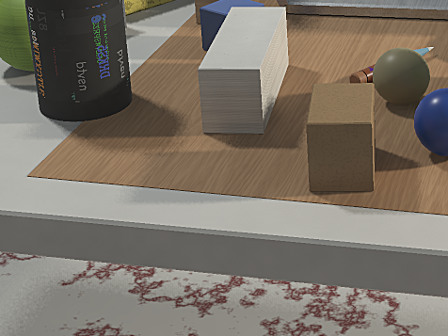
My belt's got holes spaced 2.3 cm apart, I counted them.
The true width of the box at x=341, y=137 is 4 cm.
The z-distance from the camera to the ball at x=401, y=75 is 78.7 cm.
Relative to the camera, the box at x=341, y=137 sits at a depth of 68.3 cm.
